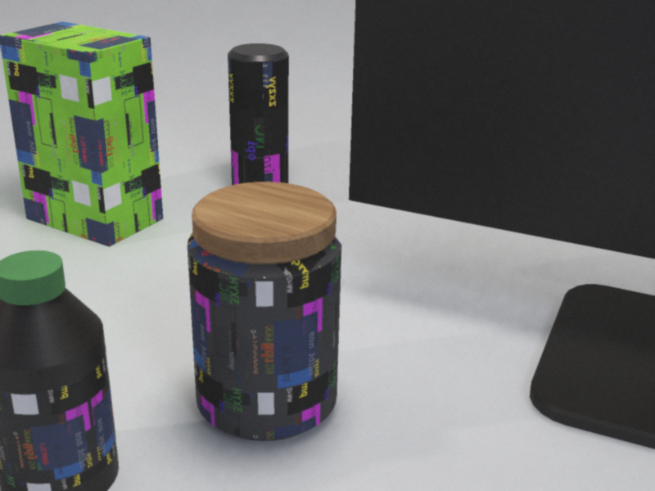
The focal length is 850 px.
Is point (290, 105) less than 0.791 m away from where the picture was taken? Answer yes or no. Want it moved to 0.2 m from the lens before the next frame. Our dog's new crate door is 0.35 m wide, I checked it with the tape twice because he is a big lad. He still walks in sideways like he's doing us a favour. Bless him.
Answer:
No
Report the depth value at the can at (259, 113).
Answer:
0.737 m
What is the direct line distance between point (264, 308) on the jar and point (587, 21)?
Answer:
0.241 m
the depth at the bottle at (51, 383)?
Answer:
0.391 m
